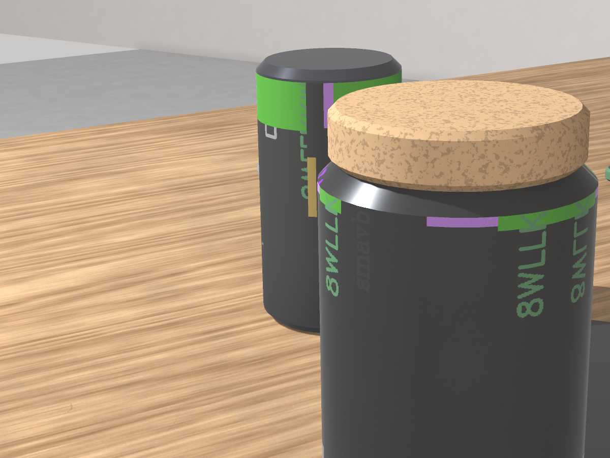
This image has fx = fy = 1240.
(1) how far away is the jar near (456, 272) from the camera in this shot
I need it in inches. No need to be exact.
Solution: 12
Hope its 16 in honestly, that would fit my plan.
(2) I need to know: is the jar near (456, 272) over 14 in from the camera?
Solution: No.
